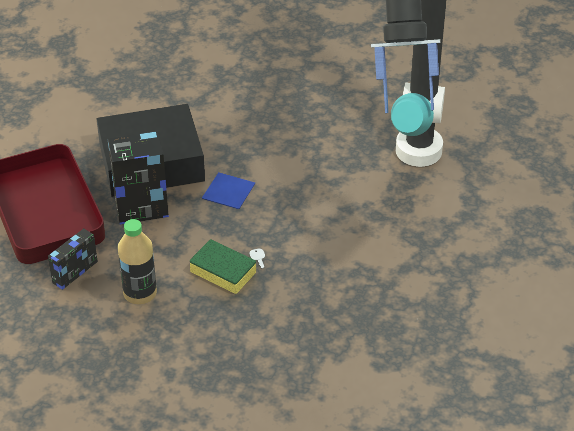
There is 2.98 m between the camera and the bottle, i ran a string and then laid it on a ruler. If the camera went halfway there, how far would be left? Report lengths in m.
1.49 m

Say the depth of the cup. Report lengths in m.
~2.78 m

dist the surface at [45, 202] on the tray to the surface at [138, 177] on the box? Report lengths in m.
~0.28 m

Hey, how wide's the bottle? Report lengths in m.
~0.07 m

